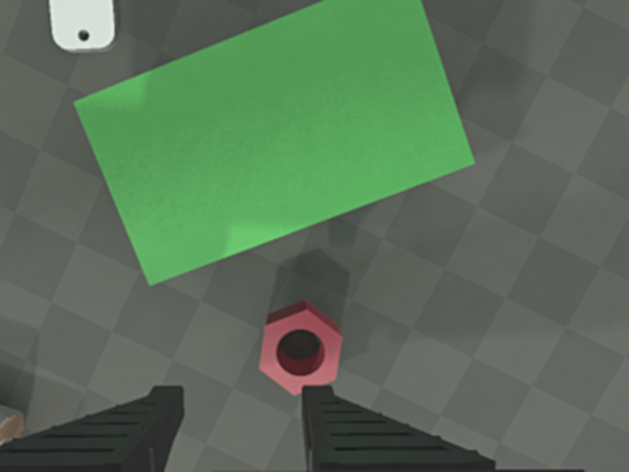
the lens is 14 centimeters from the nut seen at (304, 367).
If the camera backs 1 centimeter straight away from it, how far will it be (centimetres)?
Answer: 15 centimeters.
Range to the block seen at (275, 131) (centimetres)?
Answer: About 11 centimeters.
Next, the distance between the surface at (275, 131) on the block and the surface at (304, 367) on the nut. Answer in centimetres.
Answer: About 8 centimeters.
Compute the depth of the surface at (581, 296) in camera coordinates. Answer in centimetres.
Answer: About 15 centimeters.
